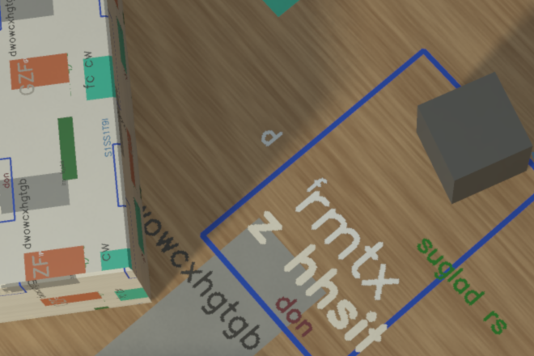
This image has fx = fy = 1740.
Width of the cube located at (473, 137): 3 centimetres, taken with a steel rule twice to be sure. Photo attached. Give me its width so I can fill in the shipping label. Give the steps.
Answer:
True size = 3.0 cm (as stated)
There's nothing to calculate: the width is 3.0 cm.
